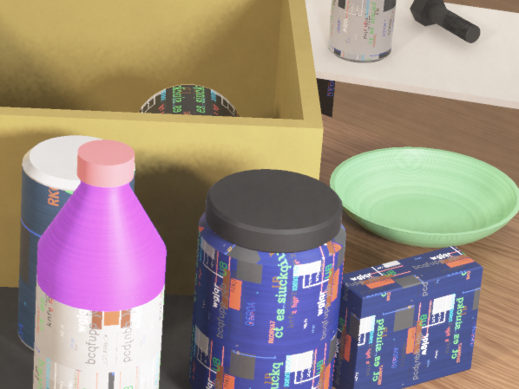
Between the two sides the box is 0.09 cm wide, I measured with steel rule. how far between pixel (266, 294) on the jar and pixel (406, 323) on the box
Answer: Somewhere around 0.11 meters.
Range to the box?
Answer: 1.42 meters, roughly.
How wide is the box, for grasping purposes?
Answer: Roughly 0.09 meters. The 0.09 cm figure must have the wrong number or unit.
